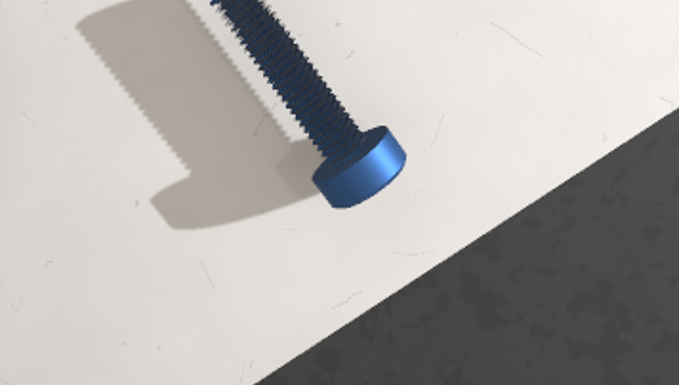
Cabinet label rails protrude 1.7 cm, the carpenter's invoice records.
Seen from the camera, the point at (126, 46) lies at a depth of 29.3 cm.
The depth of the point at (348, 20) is 30.2 cm.
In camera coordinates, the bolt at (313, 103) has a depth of 28.5 cm.
